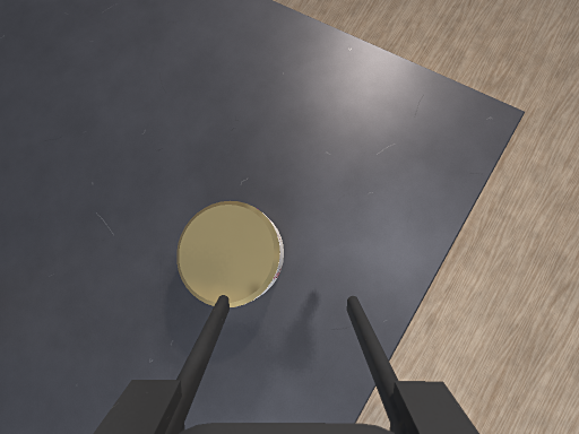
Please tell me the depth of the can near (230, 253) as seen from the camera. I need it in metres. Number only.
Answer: 0.211
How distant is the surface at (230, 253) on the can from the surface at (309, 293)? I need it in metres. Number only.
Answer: 0.078
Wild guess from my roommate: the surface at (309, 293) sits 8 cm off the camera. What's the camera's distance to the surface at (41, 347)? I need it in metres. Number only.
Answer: 0.248
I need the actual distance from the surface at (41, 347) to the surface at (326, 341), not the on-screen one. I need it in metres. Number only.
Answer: 0.262
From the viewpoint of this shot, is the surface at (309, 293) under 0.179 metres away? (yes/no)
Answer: no
